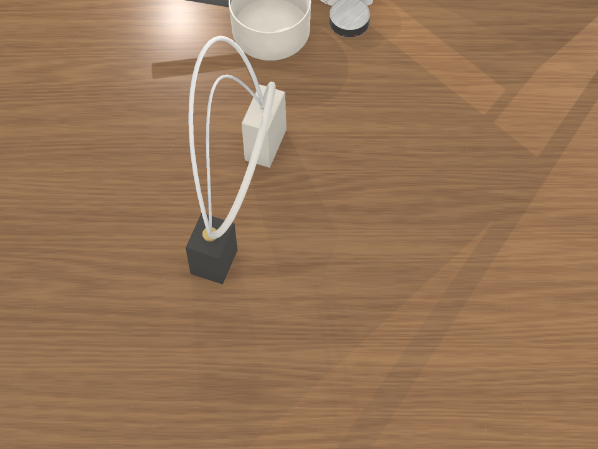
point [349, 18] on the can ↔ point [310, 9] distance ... 9 cm
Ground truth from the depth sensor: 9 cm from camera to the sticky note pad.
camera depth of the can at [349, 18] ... 263 cm
